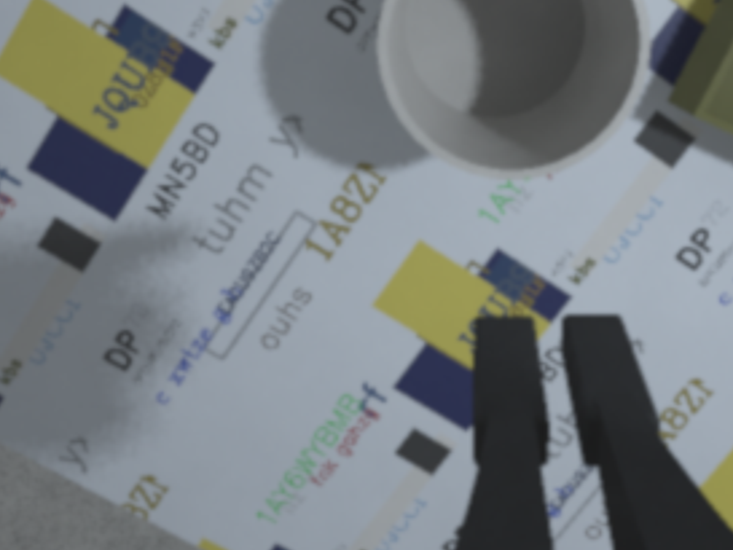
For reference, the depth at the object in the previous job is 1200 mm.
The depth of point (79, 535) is 1279 mm.
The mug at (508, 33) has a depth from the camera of 265 mm.
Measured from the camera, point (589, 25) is 252 mm away.
